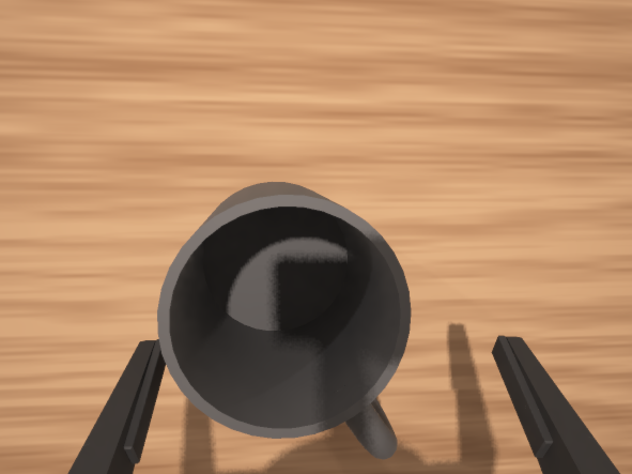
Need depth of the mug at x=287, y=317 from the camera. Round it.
0.2 meters
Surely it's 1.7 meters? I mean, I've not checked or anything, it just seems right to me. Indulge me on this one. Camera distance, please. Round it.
0.2 meters
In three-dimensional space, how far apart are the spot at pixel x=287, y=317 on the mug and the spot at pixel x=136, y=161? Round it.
0.09 meters
